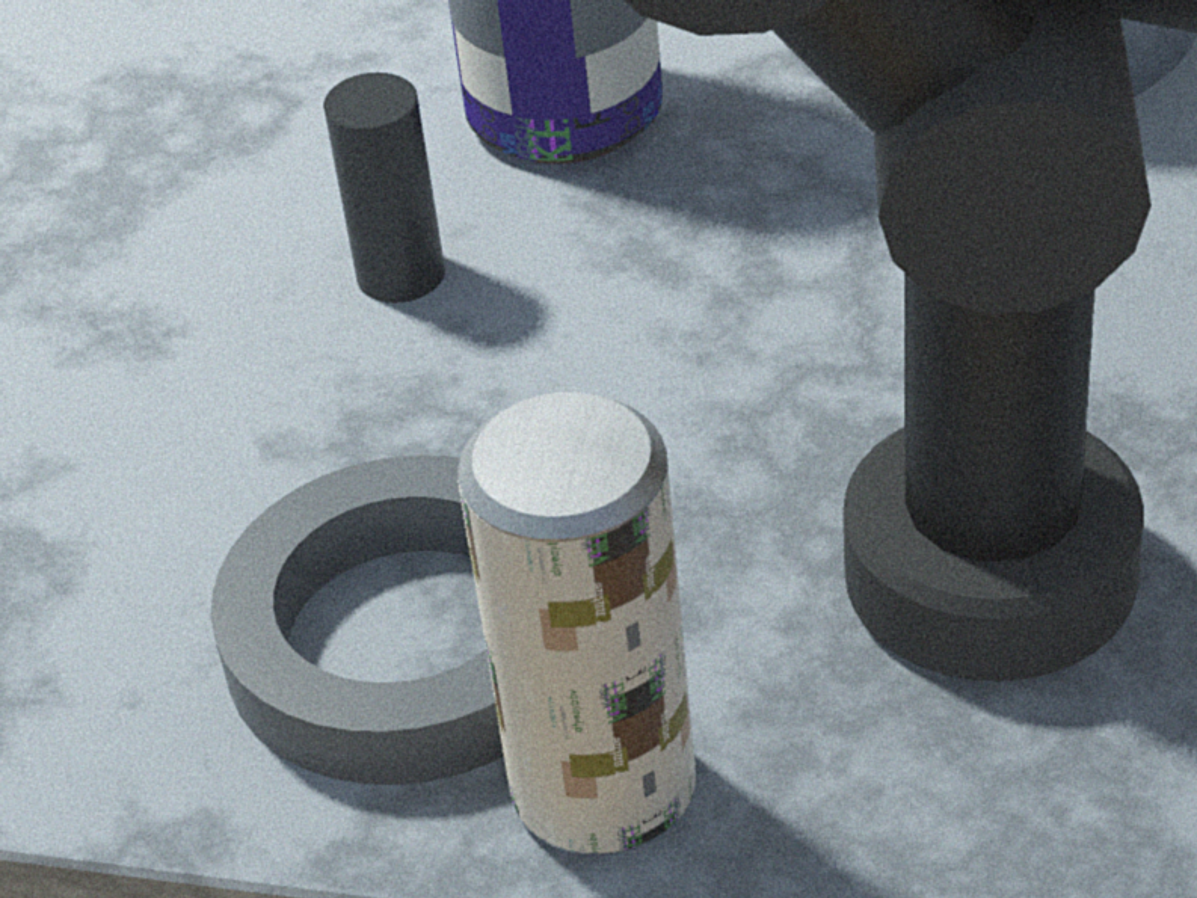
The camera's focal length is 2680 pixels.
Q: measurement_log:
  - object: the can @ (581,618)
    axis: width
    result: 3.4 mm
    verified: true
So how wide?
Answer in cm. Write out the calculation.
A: 3.4 mm can't be right, so I'll go by the picture.
Depth ≈ 70.1 cm
Endpoints: (483, 632), (681, 614)
Span in pixels = √((681 - 483)² + (632 - 614)²) = 199 px
Real span = depth · span in pixels / focal length = 70.1 · 199 / 2680 = 5.2 cm
